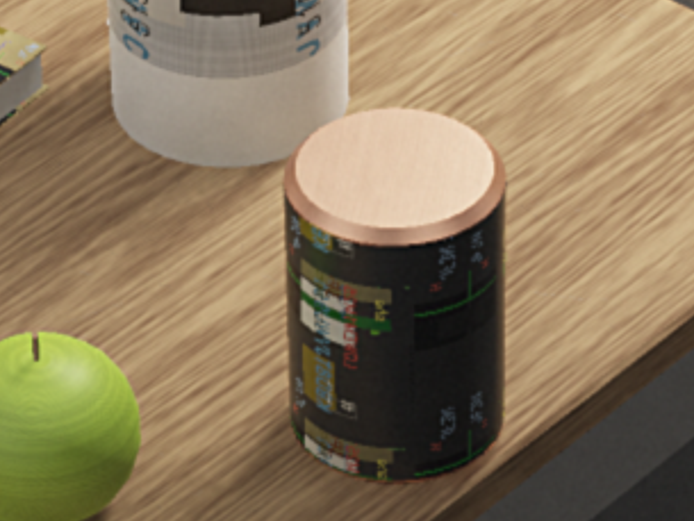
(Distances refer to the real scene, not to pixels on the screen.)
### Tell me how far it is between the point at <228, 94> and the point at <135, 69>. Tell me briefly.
Straight line: 0.04 m.

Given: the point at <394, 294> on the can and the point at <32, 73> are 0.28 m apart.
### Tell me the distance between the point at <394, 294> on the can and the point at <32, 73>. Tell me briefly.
Using the given value, 0.28 m.

